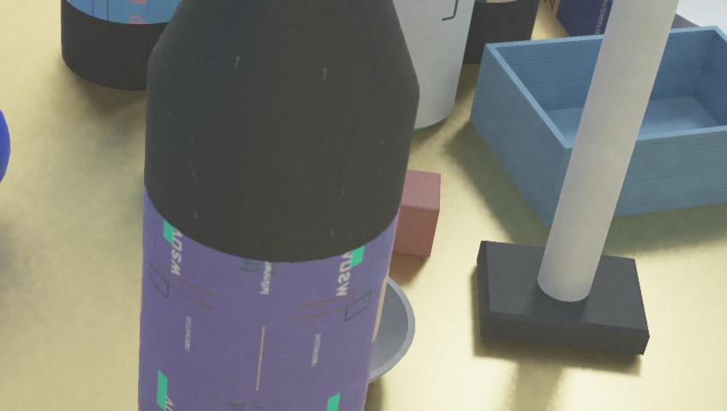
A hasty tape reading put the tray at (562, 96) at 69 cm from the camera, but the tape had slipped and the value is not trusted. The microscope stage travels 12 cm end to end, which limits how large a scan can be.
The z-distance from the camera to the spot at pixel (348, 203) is 35 cm.
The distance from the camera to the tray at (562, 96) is 71 cm.
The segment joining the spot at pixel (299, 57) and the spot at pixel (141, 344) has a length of 13 cm.
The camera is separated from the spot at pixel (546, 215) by 63 cm.
